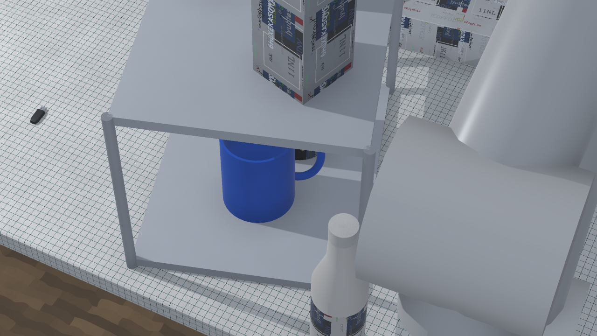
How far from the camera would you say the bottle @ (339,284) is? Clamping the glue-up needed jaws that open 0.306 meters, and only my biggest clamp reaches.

about 1.189 meters

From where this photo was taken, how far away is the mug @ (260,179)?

about 1.364 meters

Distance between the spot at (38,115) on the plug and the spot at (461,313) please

about 0.94 meters

